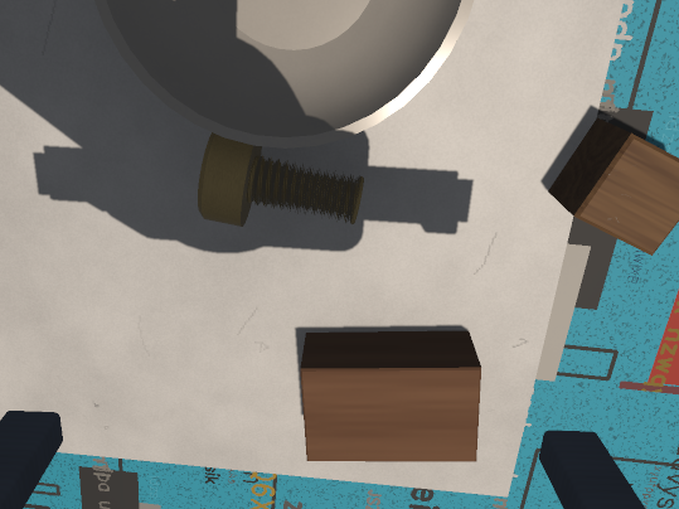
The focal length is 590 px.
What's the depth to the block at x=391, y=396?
about 20.1 centimetres

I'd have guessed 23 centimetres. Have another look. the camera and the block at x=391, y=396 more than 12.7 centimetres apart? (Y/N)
Y

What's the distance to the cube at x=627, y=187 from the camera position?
about 16.9 centimetres

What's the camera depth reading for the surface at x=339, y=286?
about 21.4 centimetres

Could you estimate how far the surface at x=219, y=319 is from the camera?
about 22 centimetres

